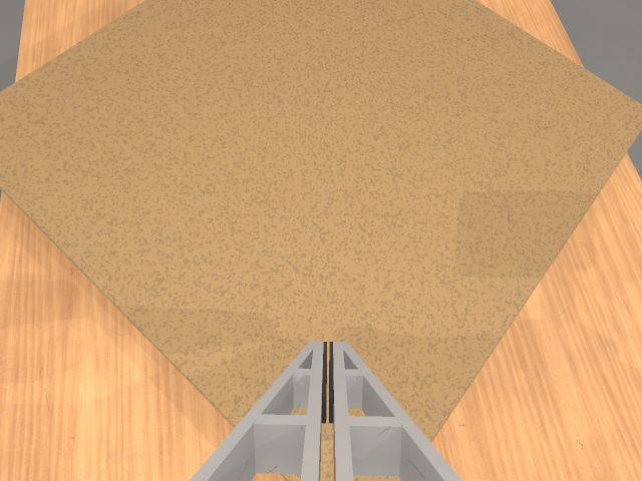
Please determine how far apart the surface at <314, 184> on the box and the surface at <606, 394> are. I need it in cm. ~18cm
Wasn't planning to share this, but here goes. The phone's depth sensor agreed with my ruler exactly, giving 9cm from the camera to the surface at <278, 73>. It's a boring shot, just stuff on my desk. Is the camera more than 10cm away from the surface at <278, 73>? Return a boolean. false
